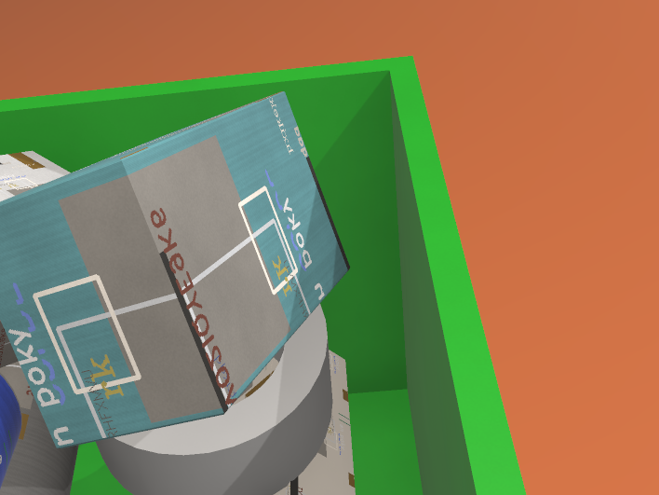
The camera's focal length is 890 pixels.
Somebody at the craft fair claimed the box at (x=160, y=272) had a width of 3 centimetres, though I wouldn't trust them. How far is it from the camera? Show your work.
Real size ≈ 8.3 cm
Edge pixels: (119, 154), (224, 412)
Apparent size = √((224 - 119)² + (412 - 154)²) = 279 px
Distance from the camera = focal length × real size / apparent size = 890 × 8.3 / 279 = 26.5 cm
